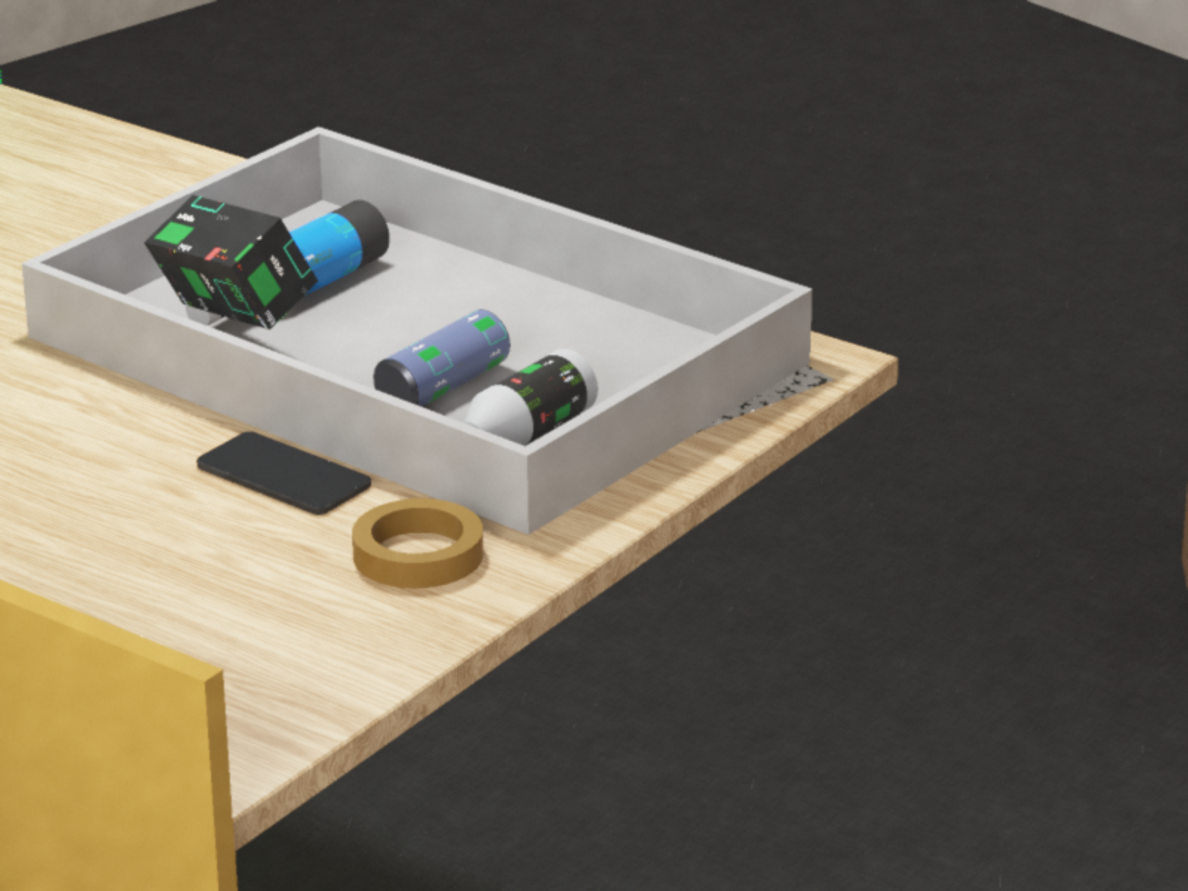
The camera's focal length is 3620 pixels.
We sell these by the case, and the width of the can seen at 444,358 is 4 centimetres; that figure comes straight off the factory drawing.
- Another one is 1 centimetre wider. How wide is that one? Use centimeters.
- Going by the figure you gave, it's 5 centimetres.
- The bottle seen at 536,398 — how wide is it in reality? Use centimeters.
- 5 centimetres
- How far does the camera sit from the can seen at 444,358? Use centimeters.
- The camera is 256 centimetres from the can seen at 444,358.
